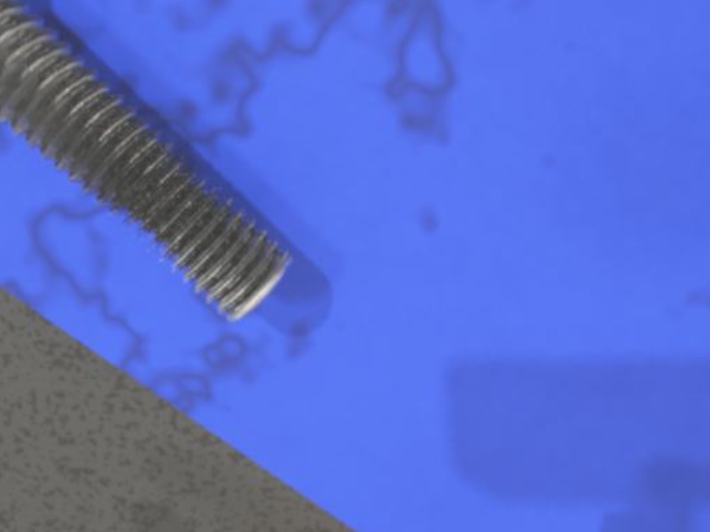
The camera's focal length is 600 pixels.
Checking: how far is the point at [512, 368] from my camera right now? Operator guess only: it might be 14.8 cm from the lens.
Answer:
~12.3 cm
